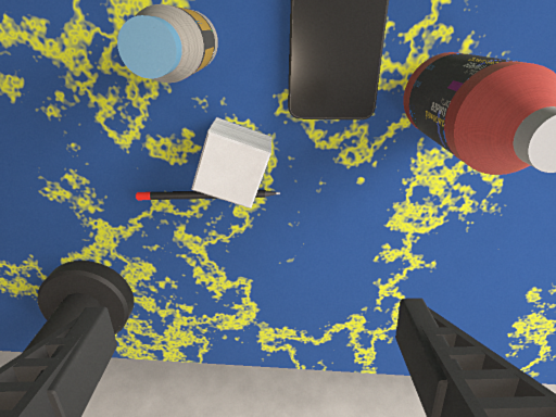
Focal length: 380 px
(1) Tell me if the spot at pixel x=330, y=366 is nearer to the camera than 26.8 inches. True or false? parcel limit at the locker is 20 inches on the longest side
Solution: true
